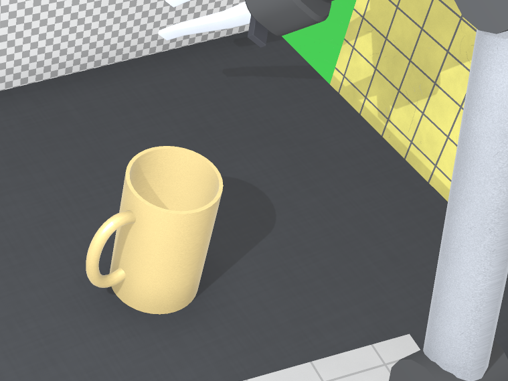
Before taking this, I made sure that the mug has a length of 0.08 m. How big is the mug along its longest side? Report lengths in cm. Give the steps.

True span = 8.0 cm, as given
Answer: 8.0 cm
